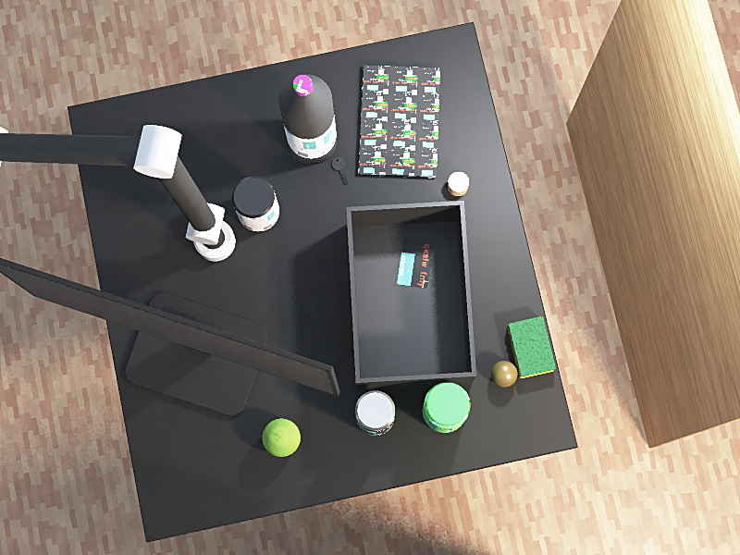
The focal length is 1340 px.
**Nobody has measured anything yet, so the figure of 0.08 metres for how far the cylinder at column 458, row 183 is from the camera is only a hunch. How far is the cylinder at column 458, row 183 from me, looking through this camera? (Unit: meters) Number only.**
2.37

